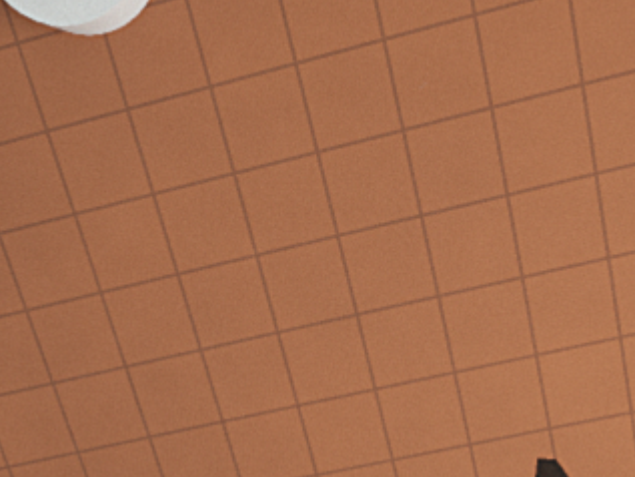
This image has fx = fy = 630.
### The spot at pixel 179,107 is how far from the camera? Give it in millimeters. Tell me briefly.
About 214 millimeters.

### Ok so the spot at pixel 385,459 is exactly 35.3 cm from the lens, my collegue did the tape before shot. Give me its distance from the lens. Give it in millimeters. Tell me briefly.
It's 353 millimeters.

